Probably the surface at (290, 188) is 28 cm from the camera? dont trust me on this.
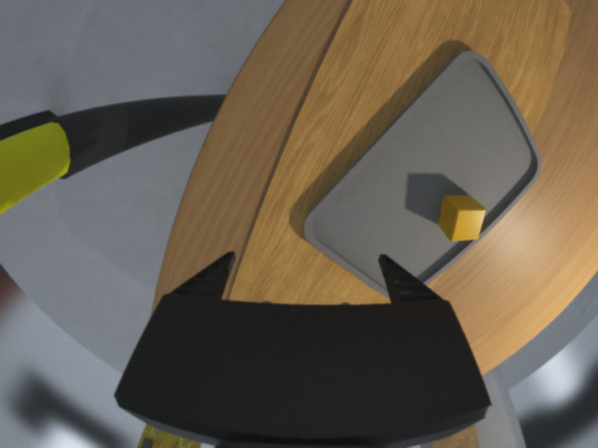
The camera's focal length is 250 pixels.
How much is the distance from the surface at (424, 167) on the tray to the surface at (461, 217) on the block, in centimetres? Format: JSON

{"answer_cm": 5.9}

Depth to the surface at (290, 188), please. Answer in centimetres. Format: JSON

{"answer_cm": 23.3}

